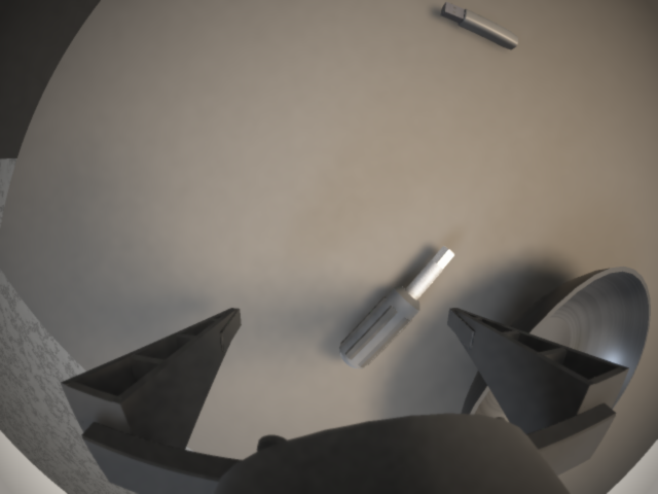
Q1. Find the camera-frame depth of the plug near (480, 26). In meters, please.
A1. 0.117

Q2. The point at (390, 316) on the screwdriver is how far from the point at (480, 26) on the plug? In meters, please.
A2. 0.171

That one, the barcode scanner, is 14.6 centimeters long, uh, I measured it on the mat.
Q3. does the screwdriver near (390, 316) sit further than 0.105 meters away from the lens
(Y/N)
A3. Y.

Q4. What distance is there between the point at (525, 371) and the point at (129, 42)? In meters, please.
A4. 0.252

